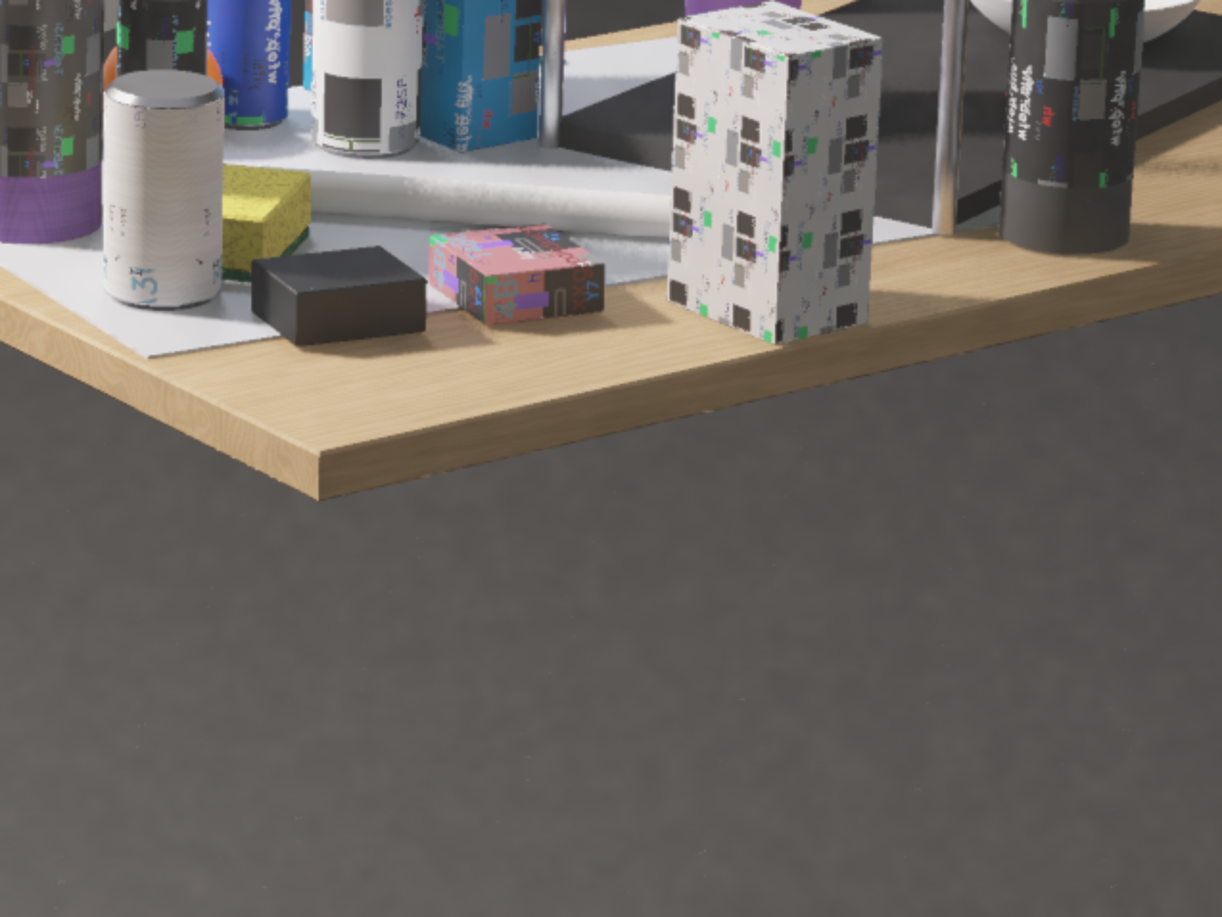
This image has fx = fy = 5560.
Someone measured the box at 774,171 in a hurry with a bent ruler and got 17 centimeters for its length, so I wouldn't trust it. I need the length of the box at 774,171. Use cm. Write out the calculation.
Depth ≈ 306.1 cm
Edge pixels: (767, 342), (781, 4)
Span in pixels = √((781 − 767)² + (342 − 4)²) = 338 px
Actual span = depth × span in pixels / focal length = 306.1 × 338 / 5560 = 18.6 cm
